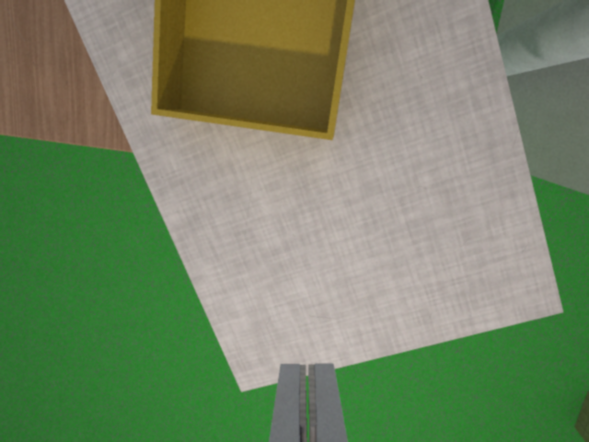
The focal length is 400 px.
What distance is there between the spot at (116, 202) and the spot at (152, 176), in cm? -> 113
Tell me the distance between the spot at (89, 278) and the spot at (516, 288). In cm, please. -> 156
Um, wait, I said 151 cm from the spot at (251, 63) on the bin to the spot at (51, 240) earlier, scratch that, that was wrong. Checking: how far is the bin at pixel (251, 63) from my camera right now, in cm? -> 42
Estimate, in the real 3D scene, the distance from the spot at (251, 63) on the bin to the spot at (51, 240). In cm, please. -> 148
